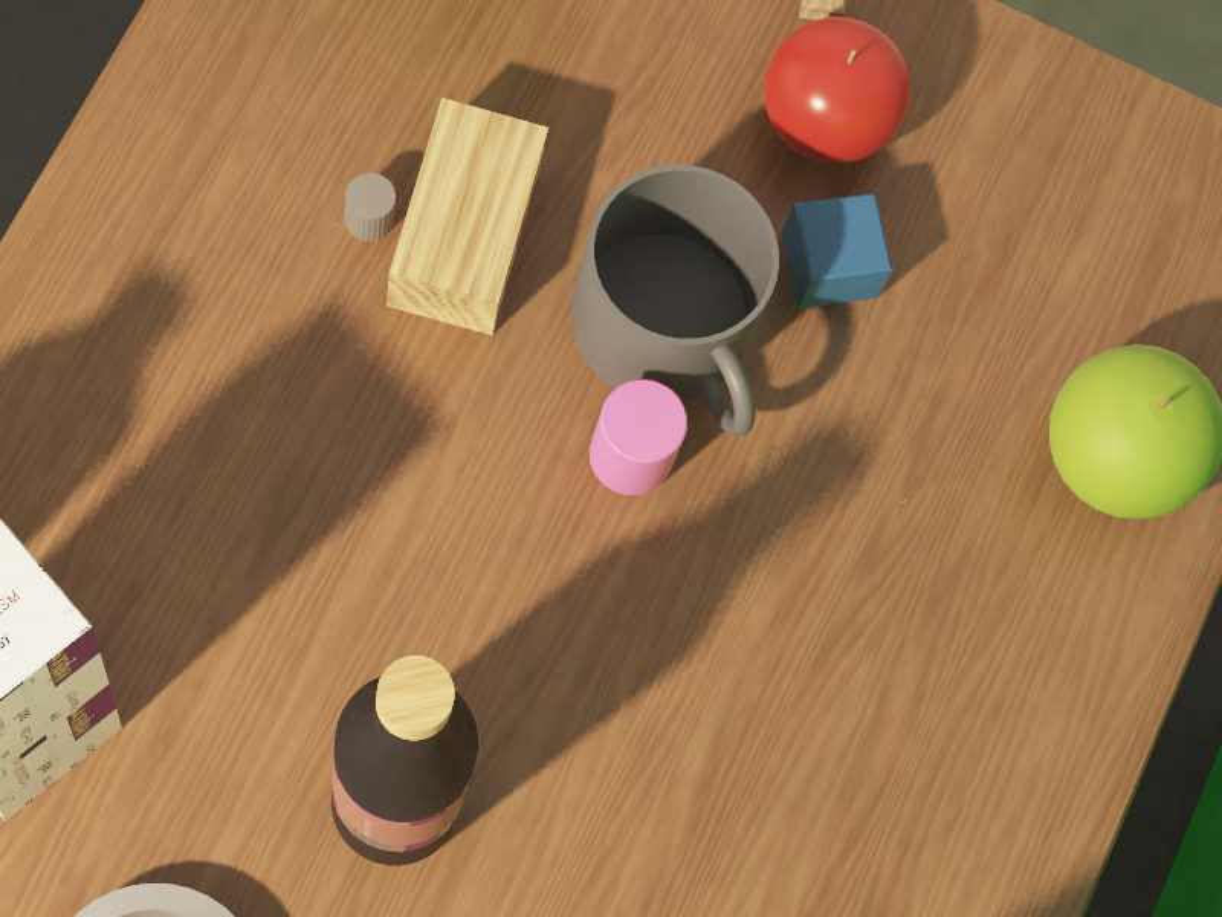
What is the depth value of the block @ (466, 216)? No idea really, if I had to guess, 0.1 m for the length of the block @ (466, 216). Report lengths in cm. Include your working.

Physical size ≈ 10.3 cm
Endpoints: (436, 318), (494, 114)
Apparent size = sqrt((494 - 436)^2 + (318 - 114)^2) = 212 px
Focal length ≈ 2770 px
Depth = focal length * physical size / apparent size = 2770 * 10.3 / 212 = 134.6 cm
